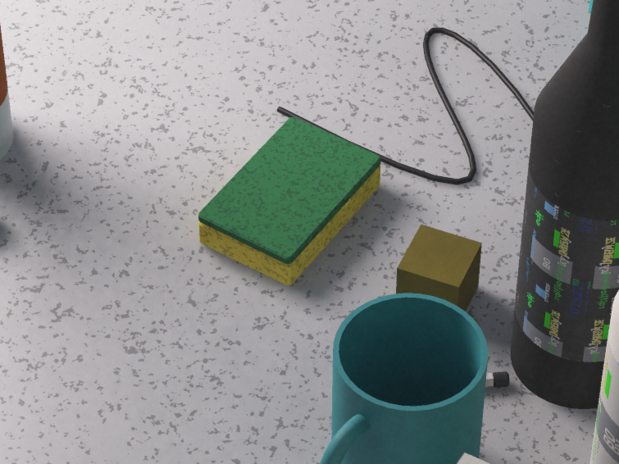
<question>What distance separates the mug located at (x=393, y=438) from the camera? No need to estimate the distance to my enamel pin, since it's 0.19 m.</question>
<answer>1.227 m.</answer>
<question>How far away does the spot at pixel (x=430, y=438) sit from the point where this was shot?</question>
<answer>1.227 m.</answer>
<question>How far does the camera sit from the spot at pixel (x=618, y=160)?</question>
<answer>1.205 m.</answer>
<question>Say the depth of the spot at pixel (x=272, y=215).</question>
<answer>1.408 m.</answer>
